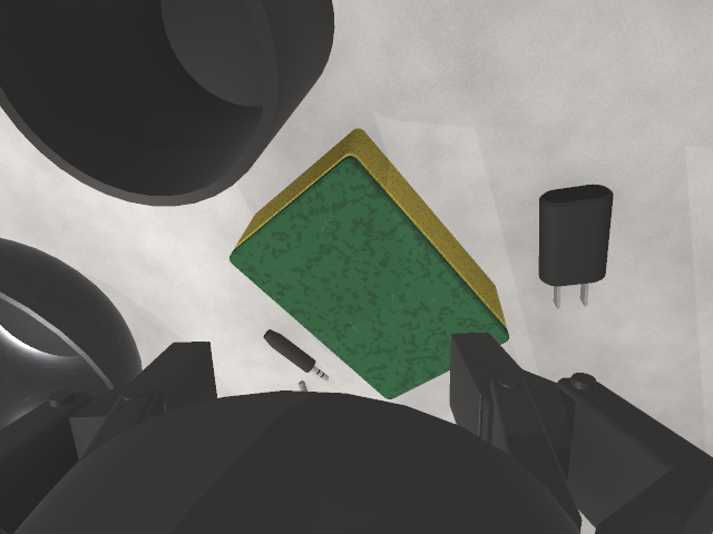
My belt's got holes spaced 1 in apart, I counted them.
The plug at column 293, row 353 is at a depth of 10.5 in.
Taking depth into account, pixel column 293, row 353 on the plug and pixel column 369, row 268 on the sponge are 4 in apart.
